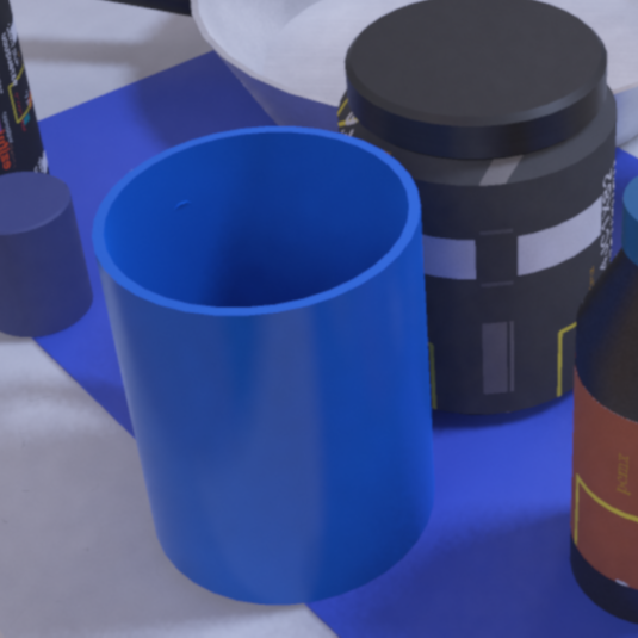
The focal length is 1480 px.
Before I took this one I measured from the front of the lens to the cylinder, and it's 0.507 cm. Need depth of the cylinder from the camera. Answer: I think there's been a mix-up: it looks like 0.507 m, not 0.507 cm.
